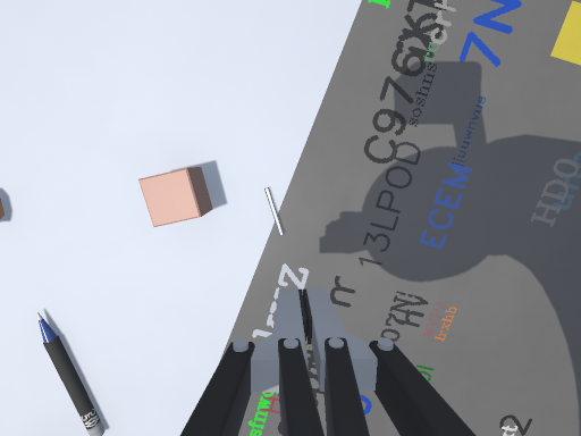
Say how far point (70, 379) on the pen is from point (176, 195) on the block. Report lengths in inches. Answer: 6.4 inches.
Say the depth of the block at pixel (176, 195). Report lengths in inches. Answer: 6.4 inches.
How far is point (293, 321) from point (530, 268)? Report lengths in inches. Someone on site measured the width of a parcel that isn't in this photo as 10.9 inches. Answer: 7.4 inches.
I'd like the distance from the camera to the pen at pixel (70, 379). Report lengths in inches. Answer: 8.1 inches.
